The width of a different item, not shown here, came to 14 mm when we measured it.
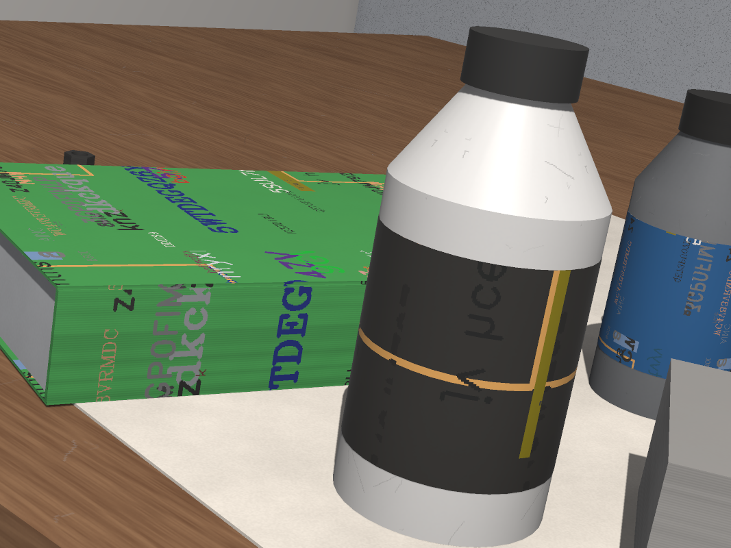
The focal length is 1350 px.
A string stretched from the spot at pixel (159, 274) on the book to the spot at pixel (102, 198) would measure 82 mm.
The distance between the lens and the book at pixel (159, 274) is 400 mm.
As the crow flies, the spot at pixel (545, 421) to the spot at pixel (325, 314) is 103 mm.
